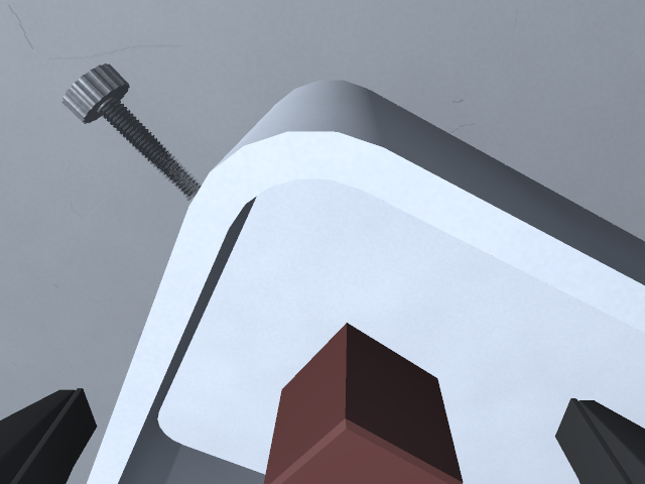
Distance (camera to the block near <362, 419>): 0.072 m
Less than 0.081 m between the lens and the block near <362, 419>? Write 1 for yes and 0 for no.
1

